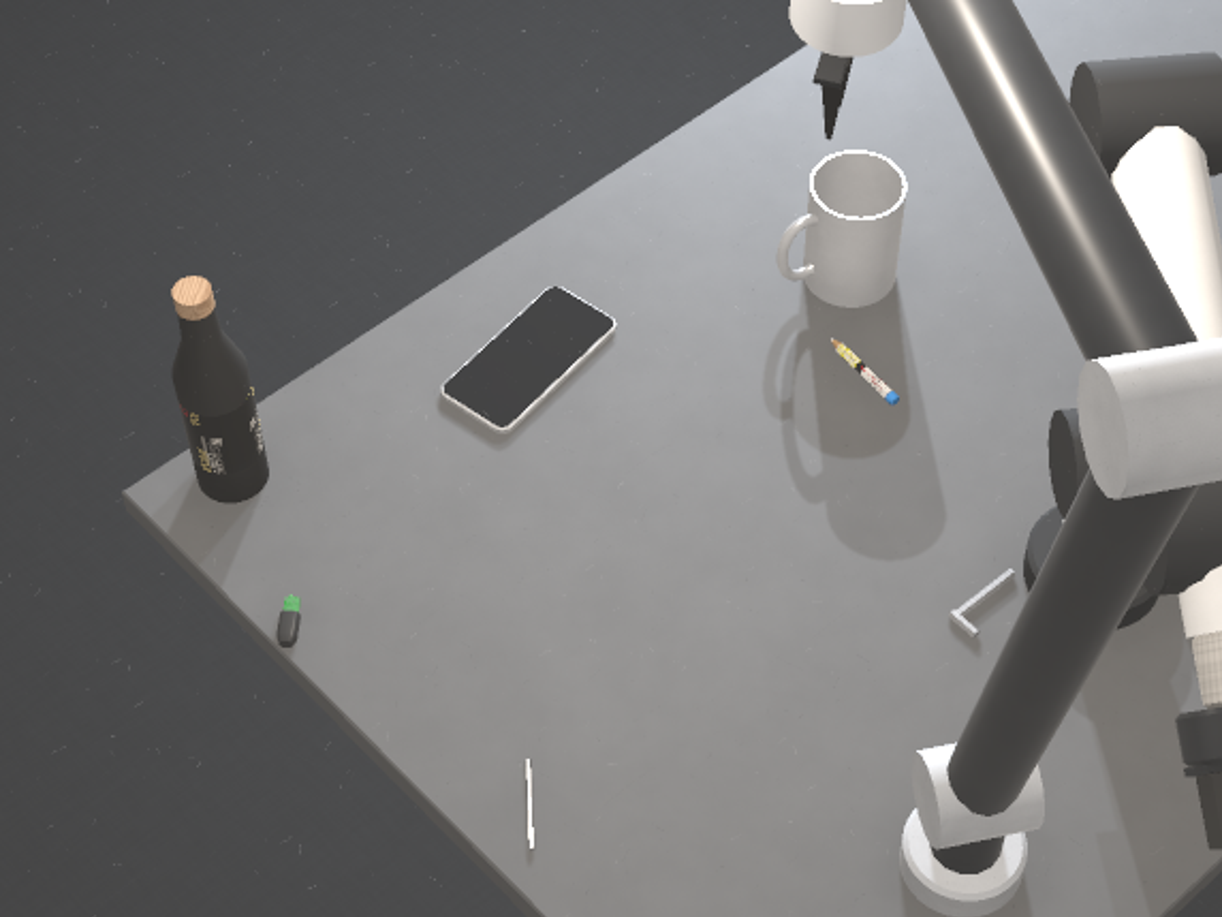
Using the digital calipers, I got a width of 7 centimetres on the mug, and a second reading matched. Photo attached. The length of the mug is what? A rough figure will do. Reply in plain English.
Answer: Along its longest axis, the mug measures 10 centimetres.
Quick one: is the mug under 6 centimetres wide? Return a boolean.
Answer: false
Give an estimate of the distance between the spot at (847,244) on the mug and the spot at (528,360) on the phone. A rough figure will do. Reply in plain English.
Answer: A string stretched from the spot at (847,244) on the mug to the spot at (528,360) on the phone would measure 23 centimetres.
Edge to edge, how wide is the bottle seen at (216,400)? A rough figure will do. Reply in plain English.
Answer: The span of the bottle seen at (216,400) from edge to edge is 4 centimetres.
